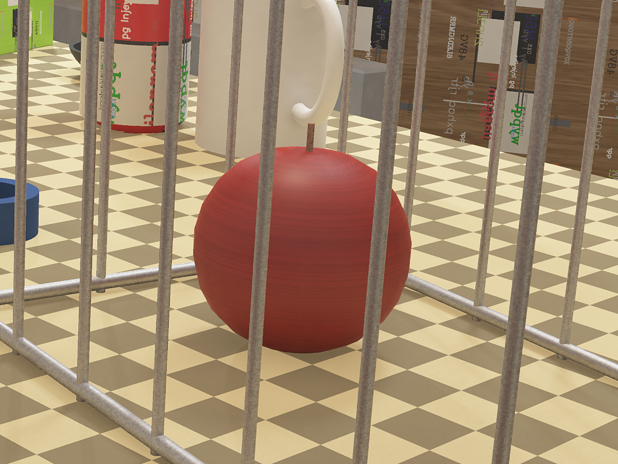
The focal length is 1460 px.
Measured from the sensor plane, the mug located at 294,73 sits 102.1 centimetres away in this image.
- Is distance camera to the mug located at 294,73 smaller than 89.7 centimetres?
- no
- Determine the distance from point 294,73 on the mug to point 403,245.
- 39.5 centimetres
